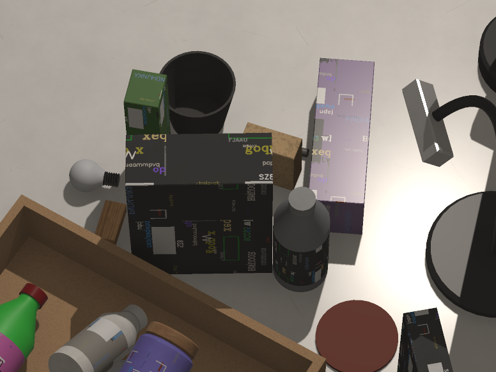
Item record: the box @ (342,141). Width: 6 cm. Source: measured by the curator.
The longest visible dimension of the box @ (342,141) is 19 cm.
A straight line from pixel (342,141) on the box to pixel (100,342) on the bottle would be 35 cm long.
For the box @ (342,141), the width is 6 cm.
